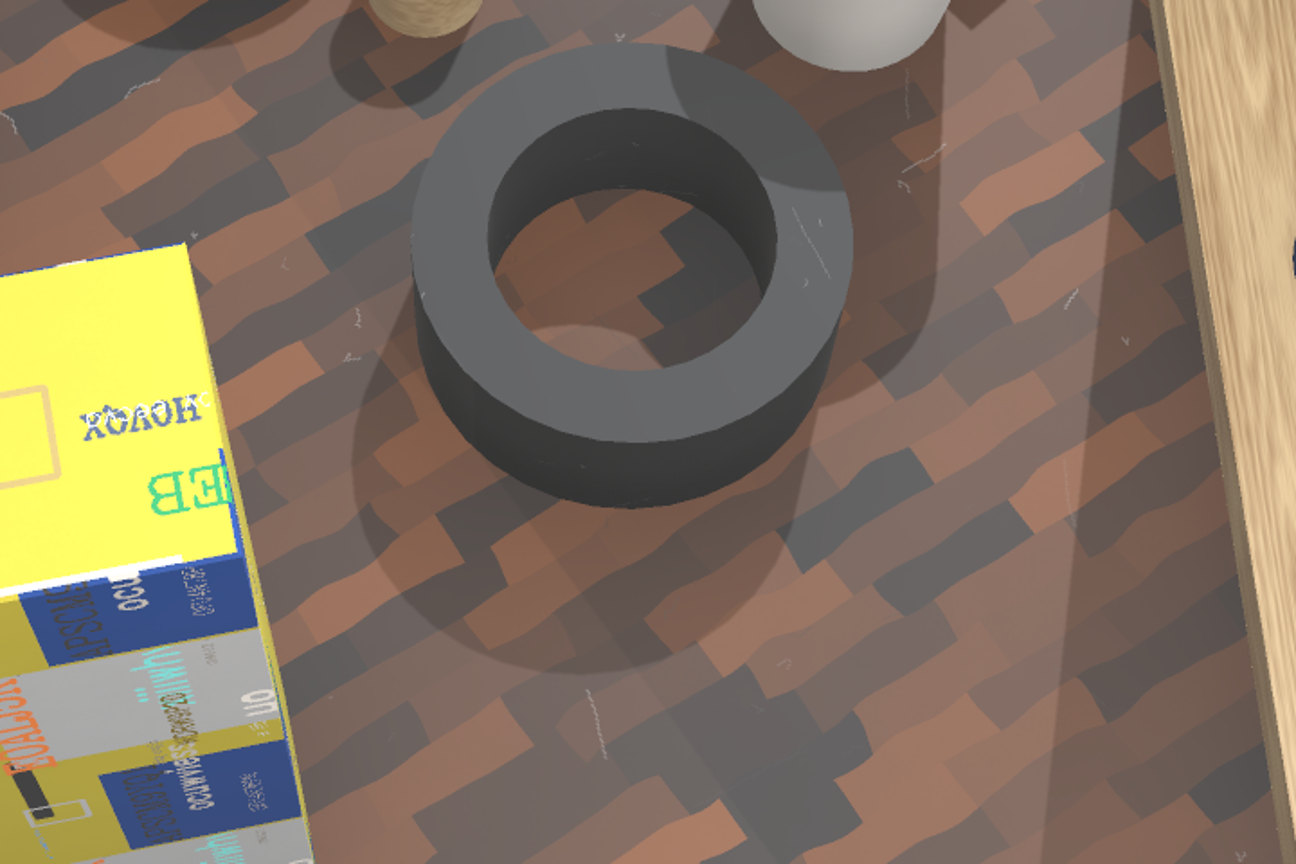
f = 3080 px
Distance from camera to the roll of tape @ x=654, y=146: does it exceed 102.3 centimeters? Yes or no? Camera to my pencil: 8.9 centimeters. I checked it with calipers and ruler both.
no
